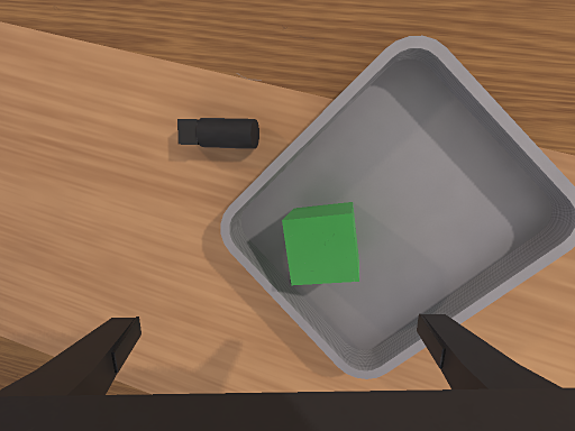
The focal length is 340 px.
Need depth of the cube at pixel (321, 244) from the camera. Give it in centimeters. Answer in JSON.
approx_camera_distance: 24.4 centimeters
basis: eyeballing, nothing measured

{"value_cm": 17.9}

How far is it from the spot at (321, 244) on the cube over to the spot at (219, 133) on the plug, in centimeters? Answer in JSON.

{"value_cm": 8.8}

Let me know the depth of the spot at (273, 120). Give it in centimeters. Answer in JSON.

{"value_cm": 21.1}

